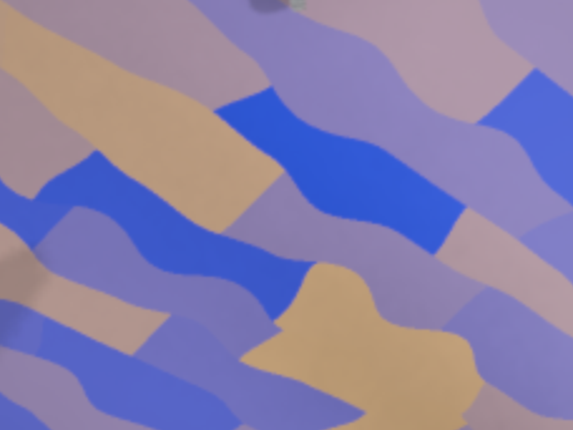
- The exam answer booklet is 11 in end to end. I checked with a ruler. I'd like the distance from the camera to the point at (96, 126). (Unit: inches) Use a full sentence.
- The point at (96, 126) has a depth from the camera of 8 in.
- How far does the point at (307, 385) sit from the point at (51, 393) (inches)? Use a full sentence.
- Taking depth into account, the point at (51, 393) and the point at (307, 385) are 3.4 in apart.
